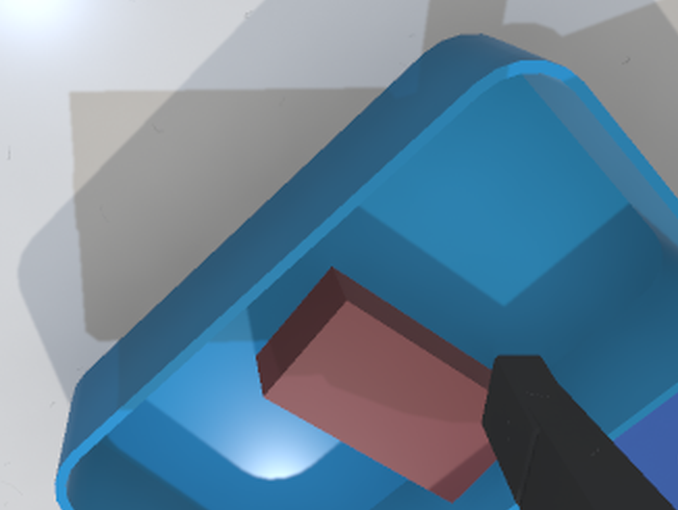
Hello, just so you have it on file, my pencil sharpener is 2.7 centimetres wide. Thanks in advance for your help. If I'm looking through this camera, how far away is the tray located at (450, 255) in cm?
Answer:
23.5
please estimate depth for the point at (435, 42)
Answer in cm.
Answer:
20.5
